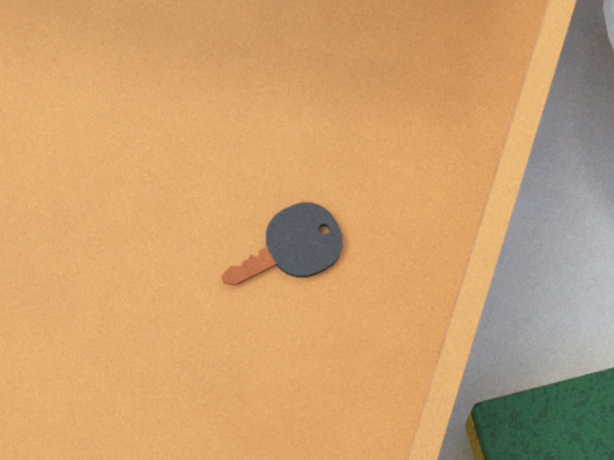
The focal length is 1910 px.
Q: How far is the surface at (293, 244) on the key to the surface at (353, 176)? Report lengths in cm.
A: 3.5 centimetres
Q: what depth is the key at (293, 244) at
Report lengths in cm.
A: 69.3 centimetres
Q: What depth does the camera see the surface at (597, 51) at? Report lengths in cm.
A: 72.5 centimetres
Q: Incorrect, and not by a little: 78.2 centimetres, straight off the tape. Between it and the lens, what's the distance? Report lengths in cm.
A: 78.2 centimetres
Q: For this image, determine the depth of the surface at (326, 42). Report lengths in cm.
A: 77.8 centimetres
